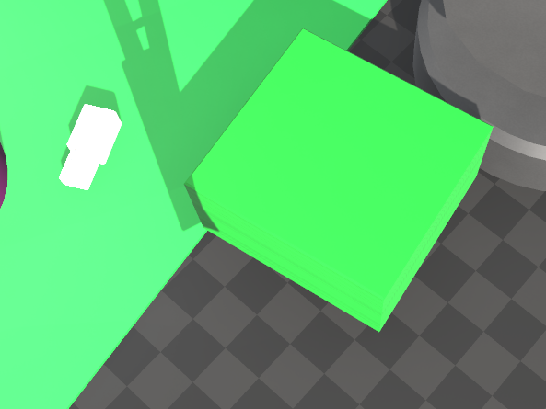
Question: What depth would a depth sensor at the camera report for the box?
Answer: 30.6cm

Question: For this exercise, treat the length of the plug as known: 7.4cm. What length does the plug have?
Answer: 7.4cm

